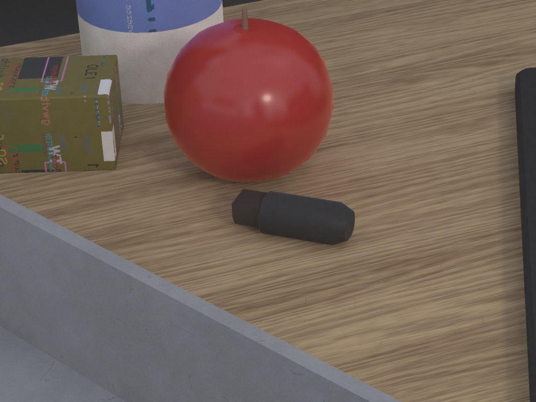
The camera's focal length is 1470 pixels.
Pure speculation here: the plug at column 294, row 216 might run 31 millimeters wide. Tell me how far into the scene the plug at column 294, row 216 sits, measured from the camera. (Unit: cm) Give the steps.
True span: about 1.9 cm
Edge pixels: (289, 238), (296, 194)
Span in pixels = sqrt((296 - 289)^2 + (238 - 194)^2) = 45 px
Distance = focal length * true span / span in pixels = 1470 * 1.9 / 45 = 62.1 cm
